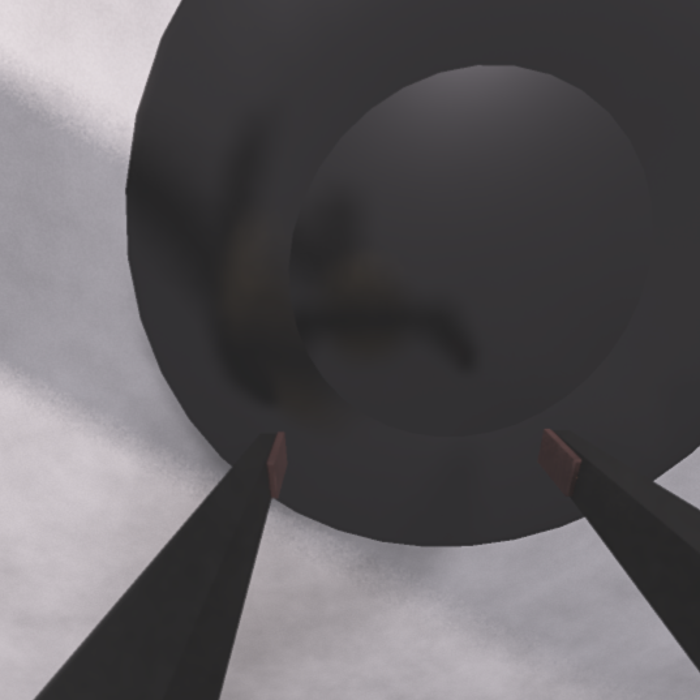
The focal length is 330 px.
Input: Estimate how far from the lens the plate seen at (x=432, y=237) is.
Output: That's 12.9 cm.
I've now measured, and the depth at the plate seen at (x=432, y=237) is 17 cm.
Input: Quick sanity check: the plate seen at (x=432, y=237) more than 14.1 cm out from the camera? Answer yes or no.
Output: yes
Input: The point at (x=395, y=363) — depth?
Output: It's 19.3 cm away.
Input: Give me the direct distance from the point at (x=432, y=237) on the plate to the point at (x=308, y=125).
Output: It comes to 7.8 cm.
